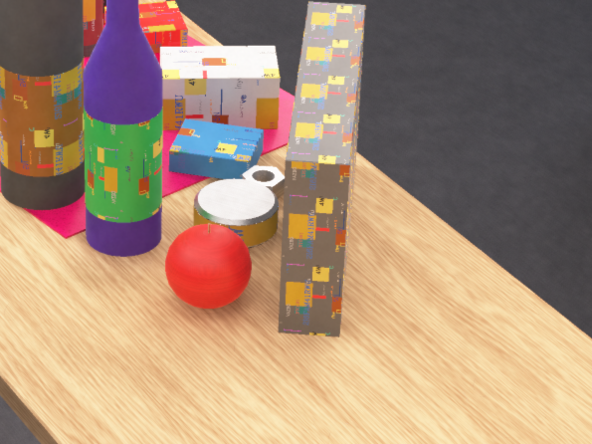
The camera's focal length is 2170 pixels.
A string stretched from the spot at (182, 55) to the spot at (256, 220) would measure 0.29 metres.
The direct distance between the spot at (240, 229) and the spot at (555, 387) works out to 0.36 metres.
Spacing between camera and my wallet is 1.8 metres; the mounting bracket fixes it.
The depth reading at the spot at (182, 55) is 2.35 metres.
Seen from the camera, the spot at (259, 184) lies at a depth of 2.2 metres.
